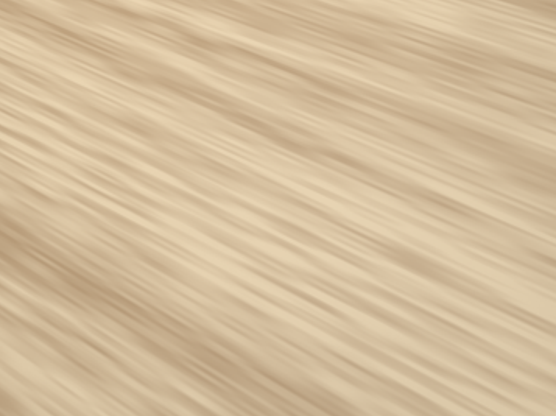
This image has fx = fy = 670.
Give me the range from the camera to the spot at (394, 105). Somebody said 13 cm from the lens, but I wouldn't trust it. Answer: About 22 cm from the camera.
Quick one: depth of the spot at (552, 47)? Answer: The depth is 21 cm.
